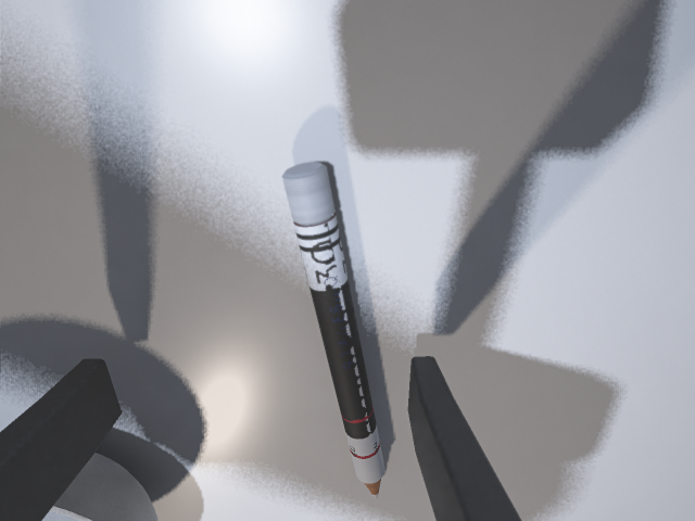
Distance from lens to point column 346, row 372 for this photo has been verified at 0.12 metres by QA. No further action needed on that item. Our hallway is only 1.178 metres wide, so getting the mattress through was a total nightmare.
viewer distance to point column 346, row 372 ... 0.12 metres.
